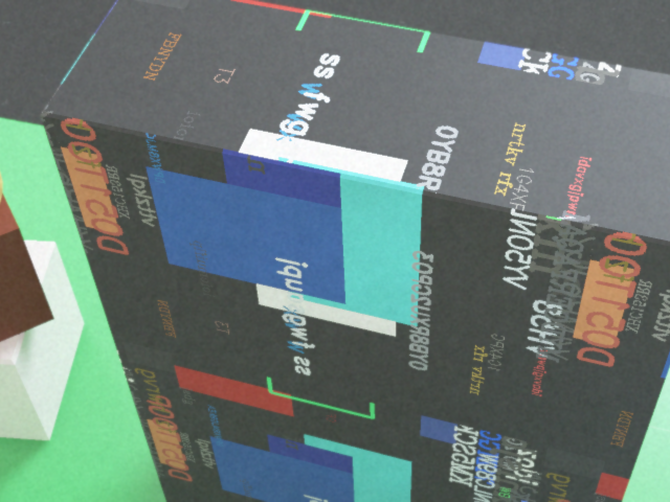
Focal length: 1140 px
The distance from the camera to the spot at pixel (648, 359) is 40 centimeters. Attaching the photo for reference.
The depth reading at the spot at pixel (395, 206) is 38 centimeters.
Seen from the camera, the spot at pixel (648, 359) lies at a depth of 40 centimeters.
